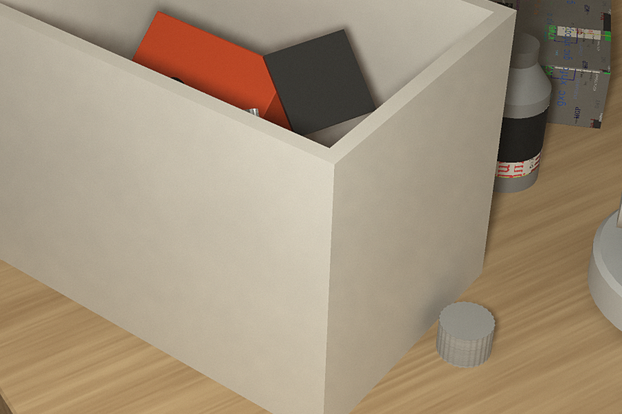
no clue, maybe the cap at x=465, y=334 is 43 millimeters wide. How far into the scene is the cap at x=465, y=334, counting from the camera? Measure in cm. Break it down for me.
Physical size ≈ 3.6 cm
Endpoints: (437, 331), (492, 338)
Size in the image = sqrt((492 - 437)^2 + (338 - 331)^2) = 55 px
Focal length ≈ 1390 px
Distance from the camera = focal length * physical size / size in the image = 1390 * 3.6 / 55 = 91.0 cm
